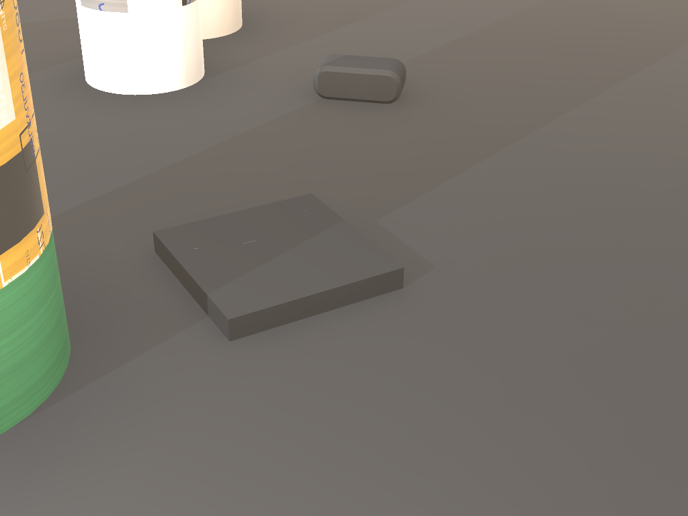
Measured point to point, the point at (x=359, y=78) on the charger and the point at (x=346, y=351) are 8 in apart.
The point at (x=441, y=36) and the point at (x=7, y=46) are 14.4 in apart.
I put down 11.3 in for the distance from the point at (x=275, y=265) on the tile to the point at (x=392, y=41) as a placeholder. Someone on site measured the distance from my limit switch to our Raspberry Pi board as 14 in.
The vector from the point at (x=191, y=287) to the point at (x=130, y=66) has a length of 7.5 in.
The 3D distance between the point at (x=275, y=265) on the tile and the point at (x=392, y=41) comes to 10.6 in.
